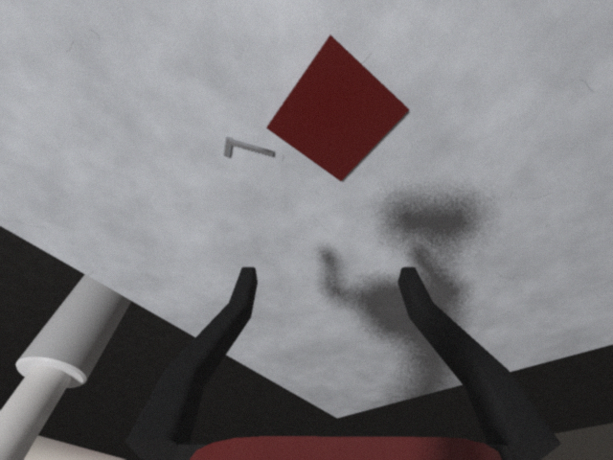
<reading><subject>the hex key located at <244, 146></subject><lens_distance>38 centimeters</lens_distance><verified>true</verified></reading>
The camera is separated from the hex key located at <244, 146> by 38 centimeters.
